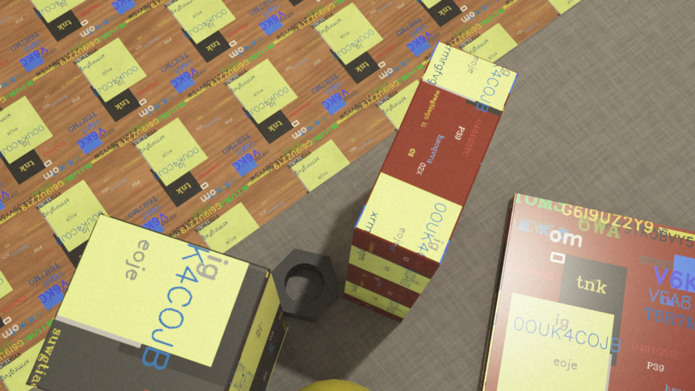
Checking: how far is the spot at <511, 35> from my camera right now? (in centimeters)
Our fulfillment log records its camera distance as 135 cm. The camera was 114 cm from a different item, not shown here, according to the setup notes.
Depth: 135 cm.

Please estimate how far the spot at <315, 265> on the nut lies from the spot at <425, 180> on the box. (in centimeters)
Straight line: 16 cm.

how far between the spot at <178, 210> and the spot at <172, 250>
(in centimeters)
It comes to 94 cm.

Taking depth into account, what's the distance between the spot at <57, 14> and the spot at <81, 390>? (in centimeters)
115 cm

